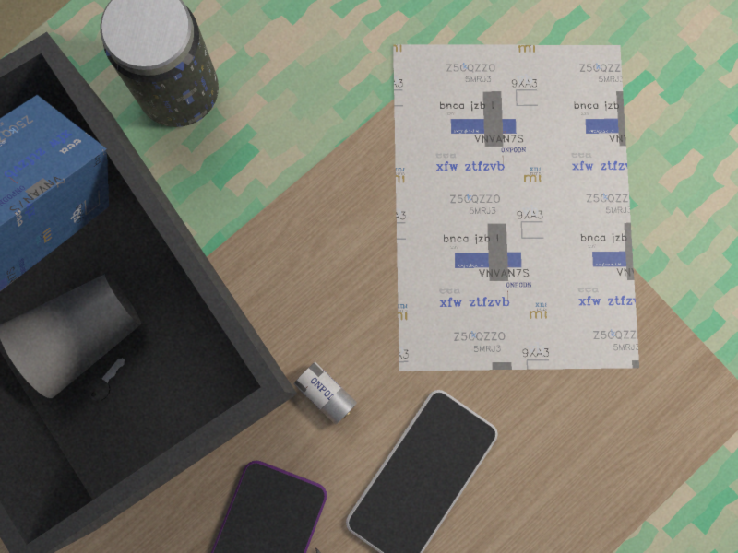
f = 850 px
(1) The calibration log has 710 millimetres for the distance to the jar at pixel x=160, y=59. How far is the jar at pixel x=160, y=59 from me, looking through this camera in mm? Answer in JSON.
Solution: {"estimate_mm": 710}
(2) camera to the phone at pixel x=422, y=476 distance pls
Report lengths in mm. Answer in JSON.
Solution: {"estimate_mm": 802}
